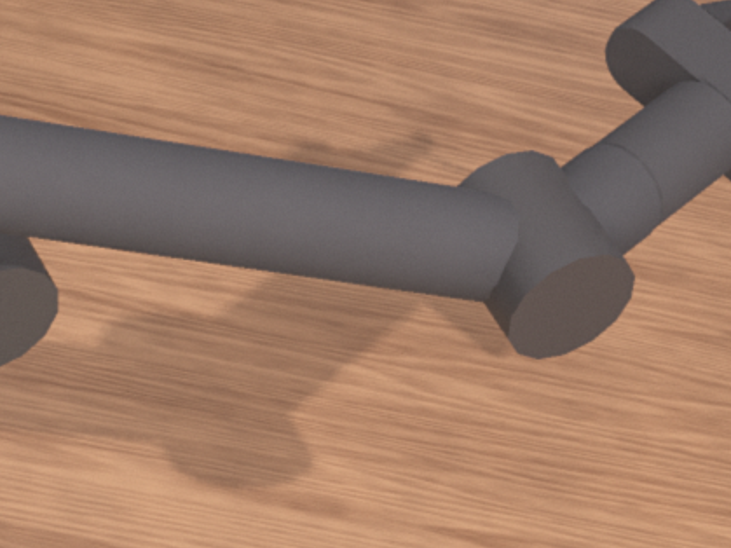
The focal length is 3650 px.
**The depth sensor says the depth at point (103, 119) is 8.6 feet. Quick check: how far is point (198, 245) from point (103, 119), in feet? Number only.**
1.8

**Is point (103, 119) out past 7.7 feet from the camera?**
yes

